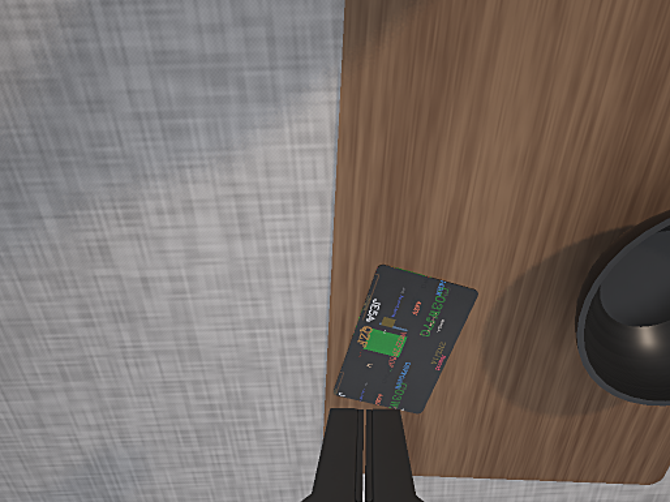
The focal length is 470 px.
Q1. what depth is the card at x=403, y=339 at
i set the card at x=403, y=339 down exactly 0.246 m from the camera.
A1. The camera is separated from the card at x=403, y=339 by 0.246 m.

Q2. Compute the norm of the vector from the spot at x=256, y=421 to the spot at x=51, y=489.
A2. The segment joining the spot at x=256, y=421 and the spot at x=51, y=489 has a length of 0.148 m.

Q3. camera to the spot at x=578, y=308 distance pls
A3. The scene depth at the spot at x=578, y=308 is 0.2 m.

